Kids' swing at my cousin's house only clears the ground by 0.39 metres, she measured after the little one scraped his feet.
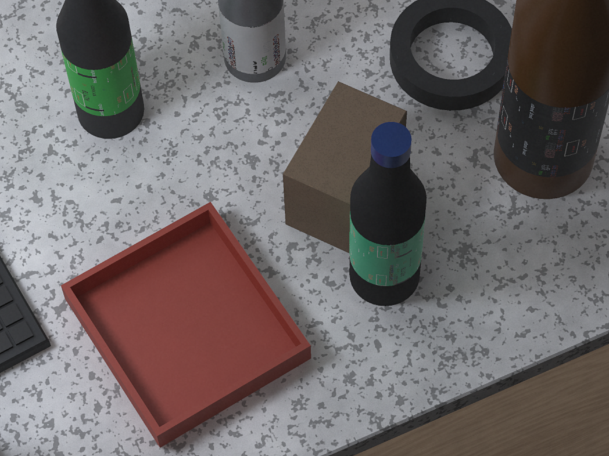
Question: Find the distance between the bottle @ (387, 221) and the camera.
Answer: 1.44 metres.

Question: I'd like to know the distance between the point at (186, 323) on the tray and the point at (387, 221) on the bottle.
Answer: 0.22 metres.

